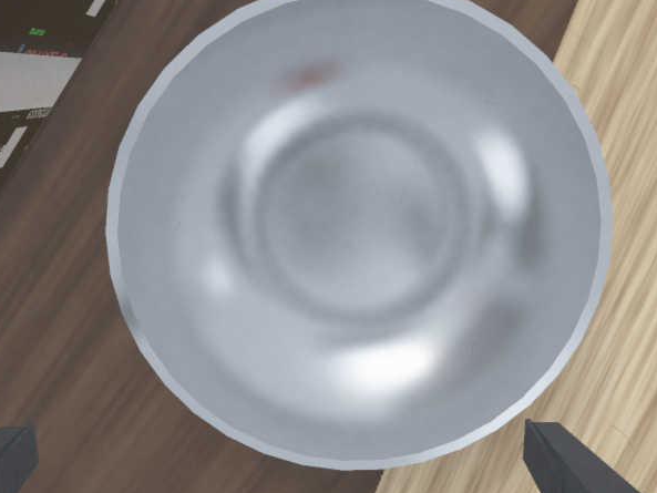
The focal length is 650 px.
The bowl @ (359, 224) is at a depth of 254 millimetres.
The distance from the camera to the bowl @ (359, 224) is 254 millimetres.
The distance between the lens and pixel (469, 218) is 253 millimetres.
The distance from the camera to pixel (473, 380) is 246 millimetres.
